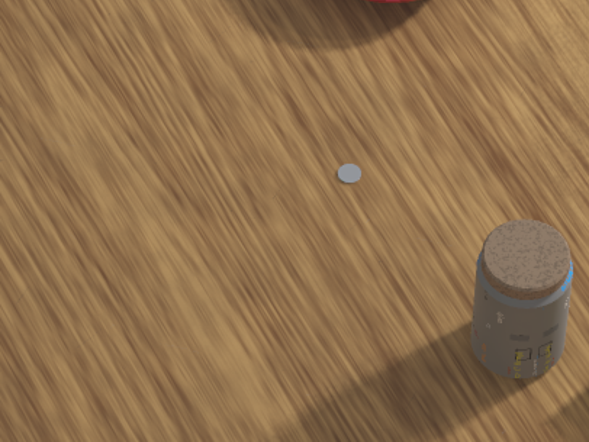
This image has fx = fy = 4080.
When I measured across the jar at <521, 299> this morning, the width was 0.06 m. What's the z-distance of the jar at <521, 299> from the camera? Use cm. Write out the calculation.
True span: about 6.0 cm (your figure)
Edges: (475, 294), (569, 302)
Span in the image = sqrt((569 - 475)^2 + (302 - 294)^2) = 94 px
Depth = focal length * true span / span in the image = 4080 * 6.0 / 94 = 260.4 cm
